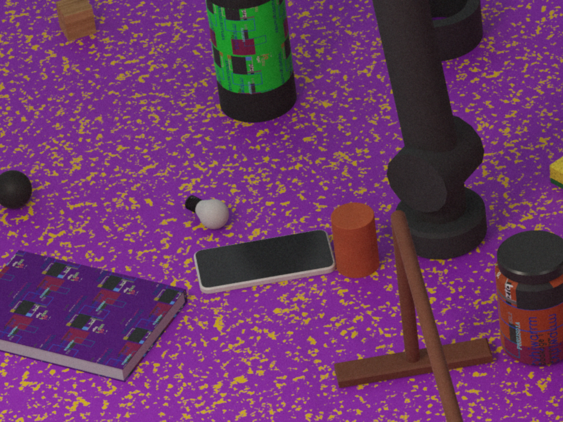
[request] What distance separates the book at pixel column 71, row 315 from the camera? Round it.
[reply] 3.7 metres
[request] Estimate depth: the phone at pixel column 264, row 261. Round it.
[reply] 3.8 metres
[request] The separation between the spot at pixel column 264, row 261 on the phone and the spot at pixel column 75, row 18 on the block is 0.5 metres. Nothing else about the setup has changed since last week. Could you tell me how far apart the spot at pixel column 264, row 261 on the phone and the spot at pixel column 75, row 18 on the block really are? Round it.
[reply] 0.5 metres
